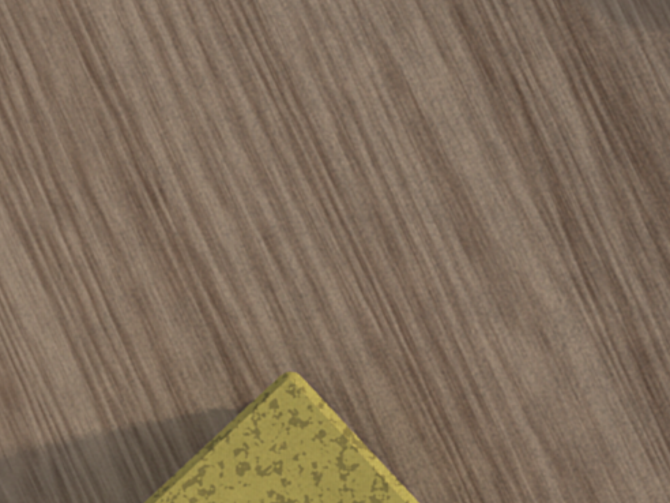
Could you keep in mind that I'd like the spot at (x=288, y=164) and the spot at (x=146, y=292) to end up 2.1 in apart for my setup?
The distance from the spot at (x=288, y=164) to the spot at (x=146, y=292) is 1.7 in.
